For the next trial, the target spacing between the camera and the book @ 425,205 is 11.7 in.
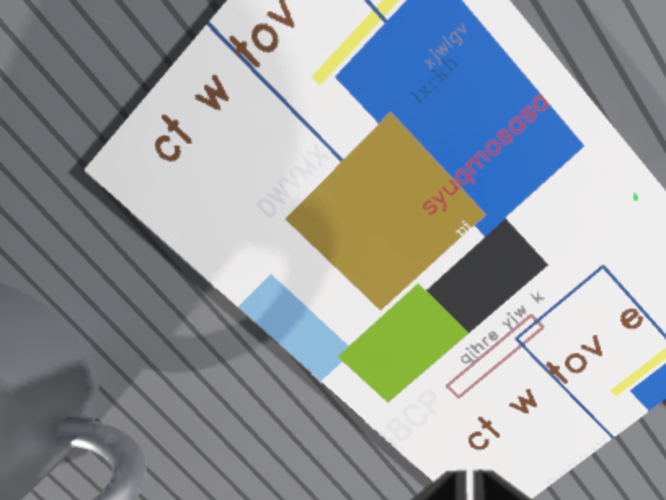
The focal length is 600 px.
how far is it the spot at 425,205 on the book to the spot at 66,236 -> 5 in
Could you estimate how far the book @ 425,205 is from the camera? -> 7.6 in
